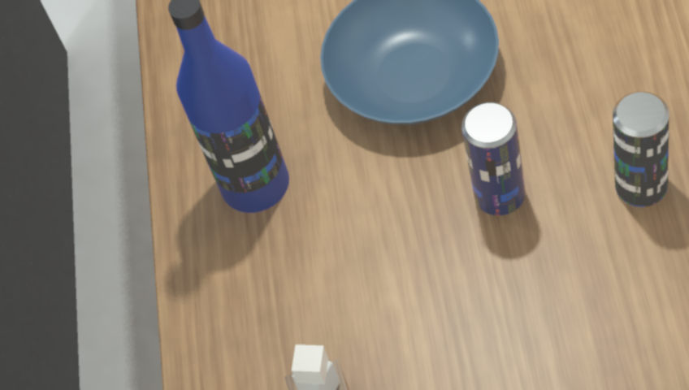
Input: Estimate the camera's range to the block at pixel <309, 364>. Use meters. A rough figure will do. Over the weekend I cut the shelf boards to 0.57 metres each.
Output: 1.4 metres from the camera.
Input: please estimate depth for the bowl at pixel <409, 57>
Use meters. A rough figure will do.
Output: Somewhere near 1.7 metres.
